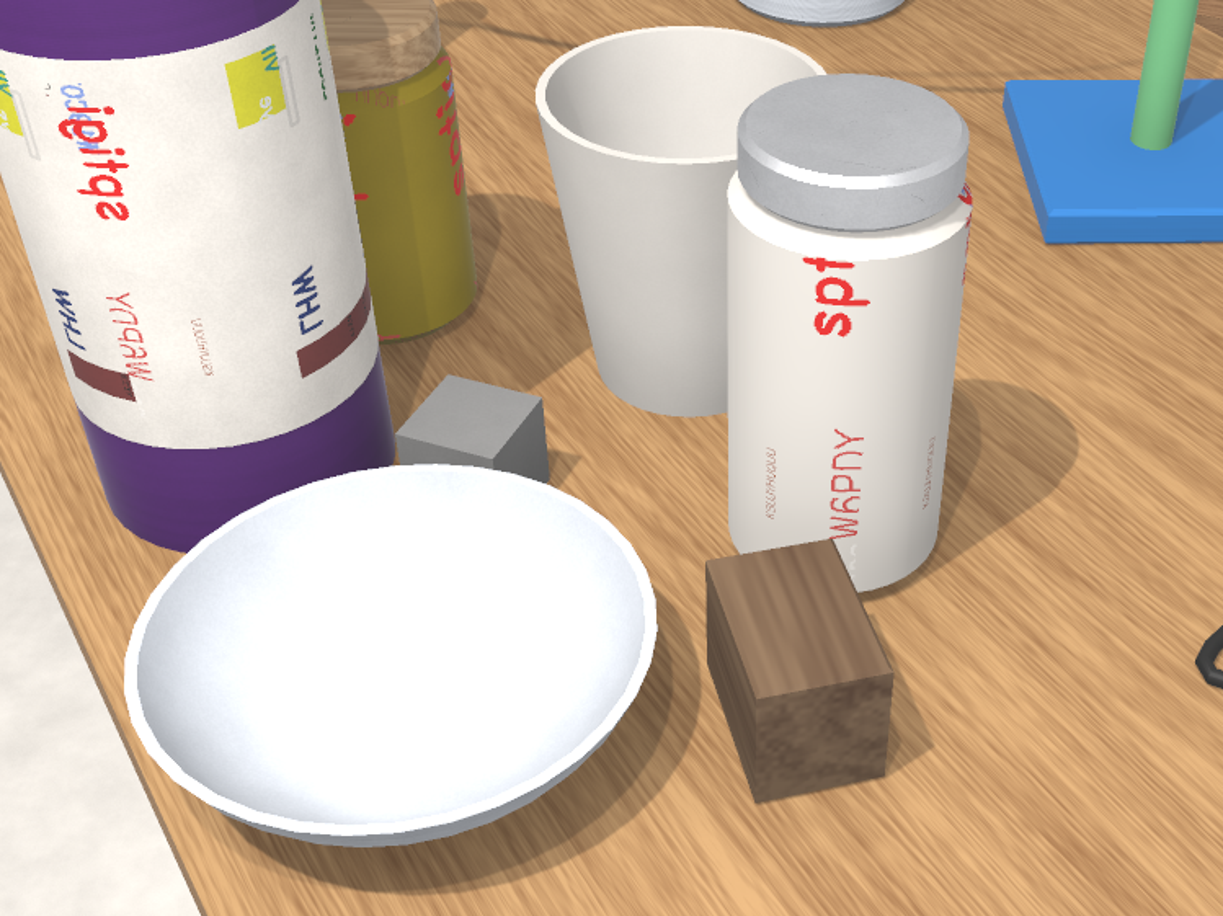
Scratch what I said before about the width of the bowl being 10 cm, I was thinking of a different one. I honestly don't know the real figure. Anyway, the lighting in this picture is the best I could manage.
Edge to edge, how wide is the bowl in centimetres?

13

